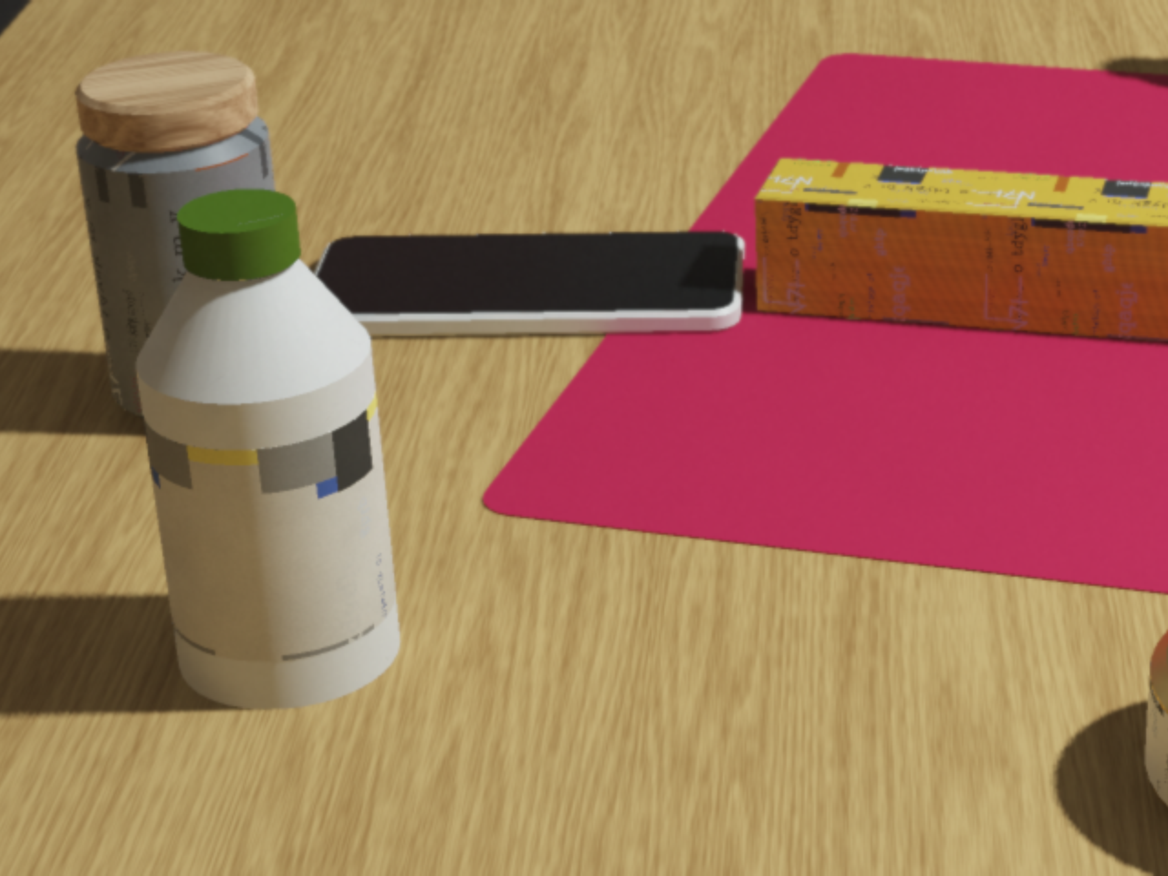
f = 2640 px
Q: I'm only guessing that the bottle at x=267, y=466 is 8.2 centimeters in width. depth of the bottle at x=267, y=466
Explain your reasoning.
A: Actual span: about 5.9 cm
Opposite edges: (149, 462), (378, 434)
Span in the image = sqrt((378 - 149)^2 + (462 - 434)^2) = 231 px
Depth = focal length * actual span / span in the image = 2640 * 5.9 / 231 = 67.4 cm
